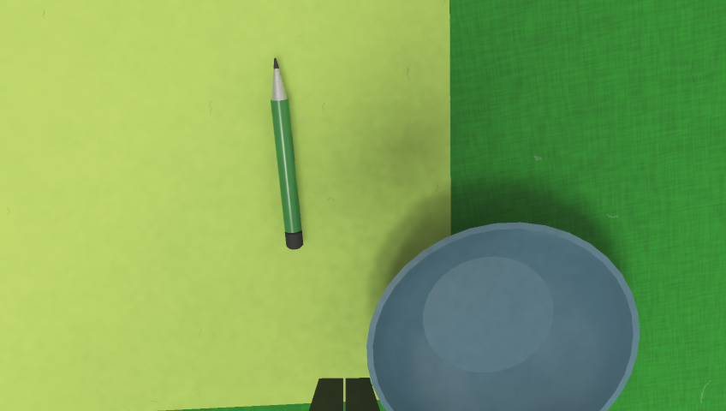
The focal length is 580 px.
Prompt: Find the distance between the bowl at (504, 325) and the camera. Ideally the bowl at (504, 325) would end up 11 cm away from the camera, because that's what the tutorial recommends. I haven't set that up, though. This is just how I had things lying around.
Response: around 30.2 cm

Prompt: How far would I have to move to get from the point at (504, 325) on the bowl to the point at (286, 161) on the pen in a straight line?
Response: around 14.2 cm

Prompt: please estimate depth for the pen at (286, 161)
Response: around 26.8 cm

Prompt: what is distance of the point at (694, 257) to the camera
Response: around 29.5 cm

